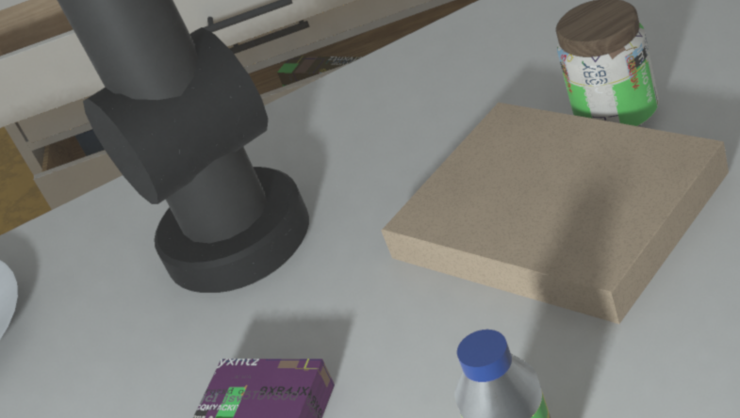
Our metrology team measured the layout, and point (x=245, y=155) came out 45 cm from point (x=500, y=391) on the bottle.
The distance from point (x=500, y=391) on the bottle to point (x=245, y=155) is 45 cm.
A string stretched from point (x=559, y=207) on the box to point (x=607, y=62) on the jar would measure 16 cm.
